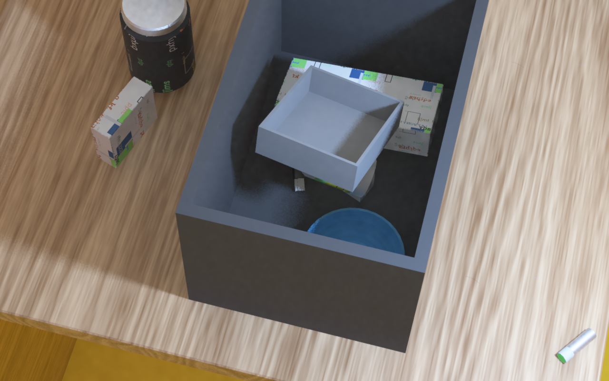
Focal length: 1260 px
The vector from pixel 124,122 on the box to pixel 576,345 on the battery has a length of 0.6 m.
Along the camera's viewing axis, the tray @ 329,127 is 1.4 m out.
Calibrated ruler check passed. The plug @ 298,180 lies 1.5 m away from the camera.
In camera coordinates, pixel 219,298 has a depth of 1.4 m.
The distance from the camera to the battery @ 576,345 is 1.4 m.
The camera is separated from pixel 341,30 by 1.5 m.
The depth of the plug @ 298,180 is 1.5 m.
